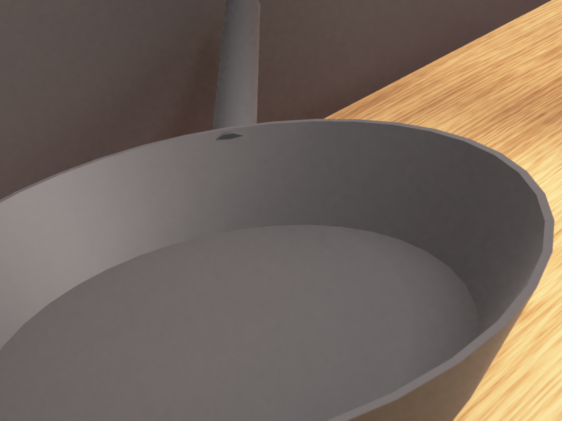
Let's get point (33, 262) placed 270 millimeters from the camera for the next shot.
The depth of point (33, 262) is 398 millimeters.
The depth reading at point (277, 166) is 429 millimeters.
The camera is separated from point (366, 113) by 556 millimeters.
